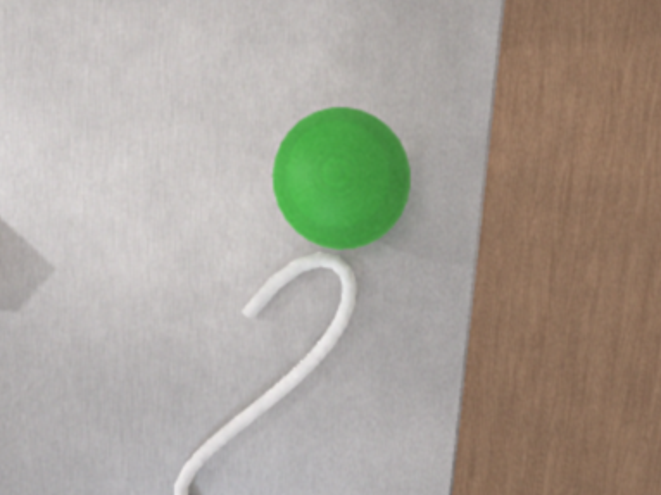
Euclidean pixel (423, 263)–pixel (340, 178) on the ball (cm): 7
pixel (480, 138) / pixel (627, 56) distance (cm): 102
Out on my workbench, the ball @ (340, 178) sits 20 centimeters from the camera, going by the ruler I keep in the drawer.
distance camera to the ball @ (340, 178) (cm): 20
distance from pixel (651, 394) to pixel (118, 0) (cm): 120
